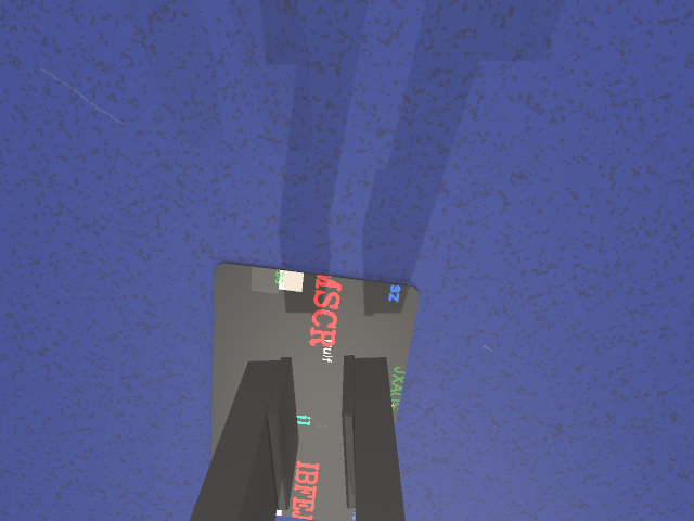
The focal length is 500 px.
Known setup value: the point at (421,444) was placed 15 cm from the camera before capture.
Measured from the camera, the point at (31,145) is 12.2 cm away.
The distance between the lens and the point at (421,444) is 15 cm.
